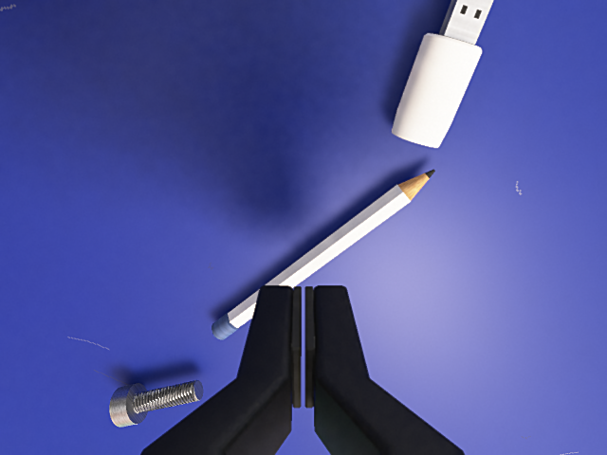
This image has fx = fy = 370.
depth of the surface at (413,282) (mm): 134
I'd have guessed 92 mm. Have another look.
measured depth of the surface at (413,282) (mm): 134
